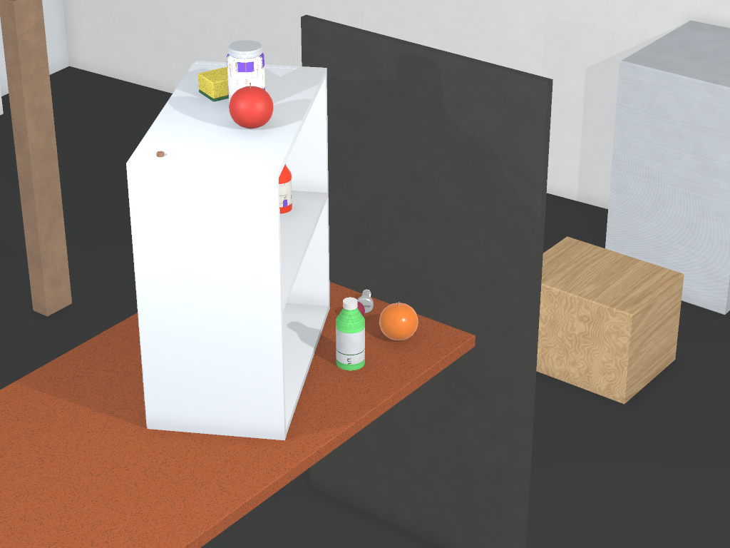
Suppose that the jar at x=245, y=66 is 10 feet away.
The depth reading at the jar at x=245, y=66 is 10 feet.
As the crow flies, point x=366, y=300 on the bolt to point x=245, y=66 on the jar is 2 feet.
